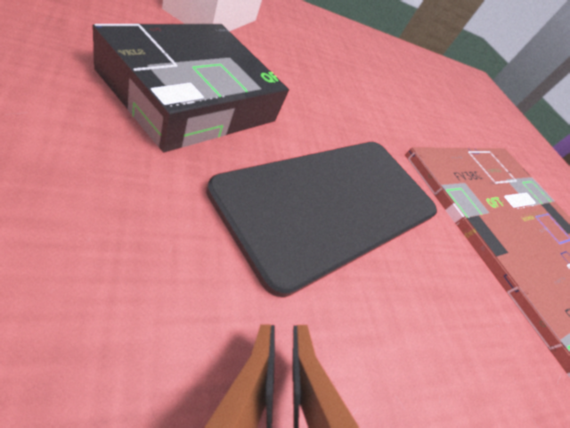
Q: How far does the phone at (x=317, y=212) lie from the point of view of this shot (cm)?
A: About 20 cm
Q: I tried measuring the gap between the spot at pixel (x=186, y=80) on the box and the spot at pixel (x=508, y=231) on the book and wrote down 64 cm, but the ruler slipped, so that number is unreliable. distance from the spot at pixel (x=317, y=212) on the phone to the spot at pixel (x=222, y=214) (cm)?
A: About 6 cm
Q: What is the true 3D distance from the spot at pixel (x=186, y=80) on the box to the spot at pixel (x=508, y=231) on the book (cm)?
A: About 26 cm
